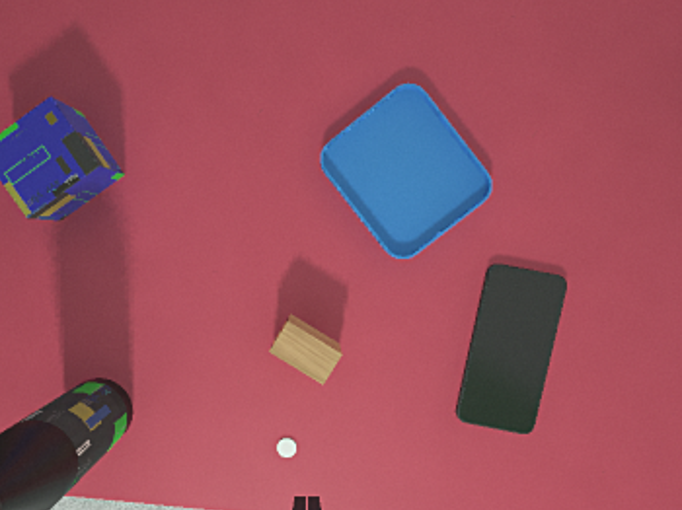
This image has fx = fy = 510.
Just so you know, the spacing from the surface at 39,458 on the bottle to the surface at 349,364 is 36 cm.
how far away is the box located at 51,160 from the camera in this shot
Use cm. 54.9 cm
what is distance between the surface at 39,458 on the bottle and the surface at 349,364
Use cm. 36 cm
